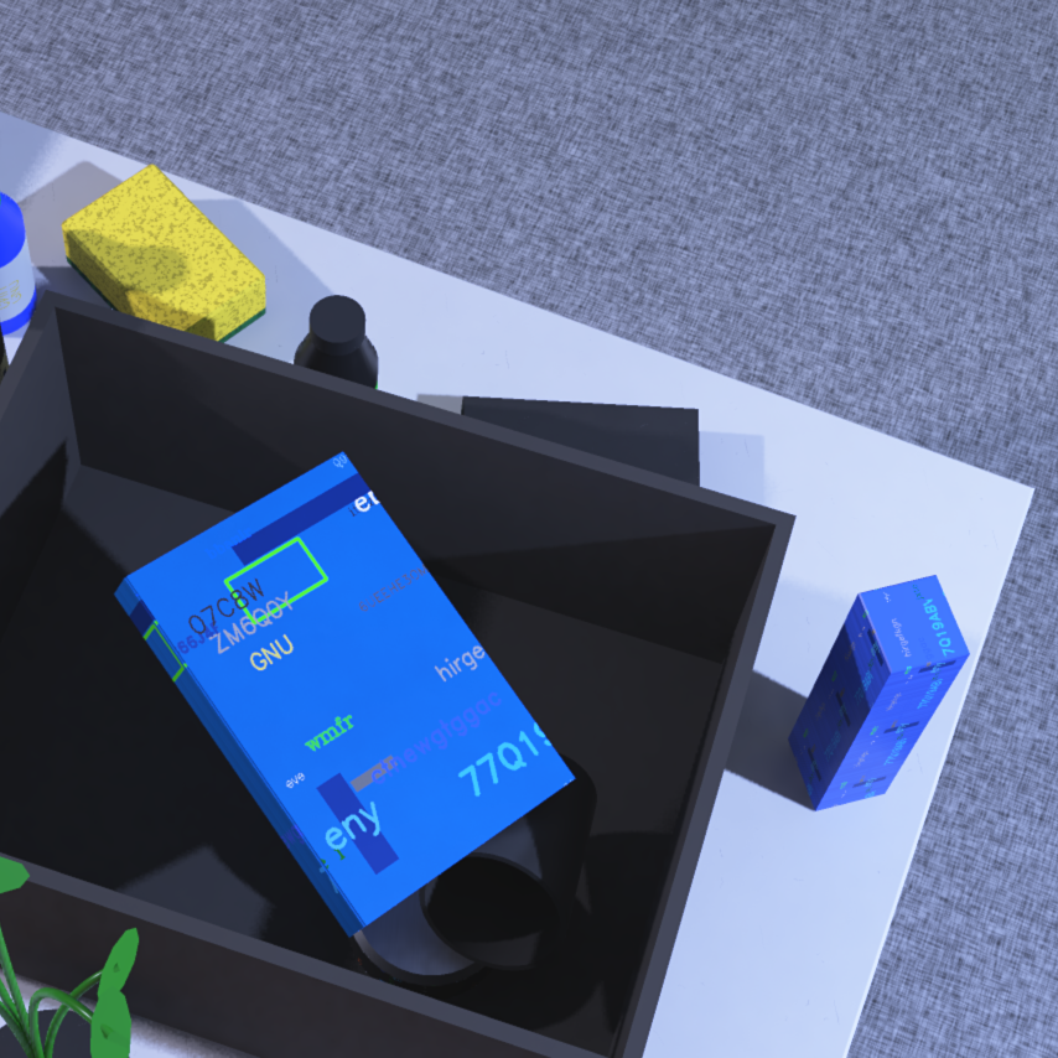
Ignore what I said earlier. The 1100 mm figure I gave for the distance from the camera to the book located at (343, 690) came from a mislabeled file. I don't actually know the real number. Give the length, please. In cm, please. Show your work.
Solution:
Depth ~ 112.1 cm
Edges: (225, 521), (462, 857)
Span in pixels = sqrt((462 - 225)**2 + (857 - 521)**2) = 411 px
Focal length ~ 2350 px
Physical span = depth * span in pixels / focal length = 112.1 * 411 / 2350 = 19.6 cm
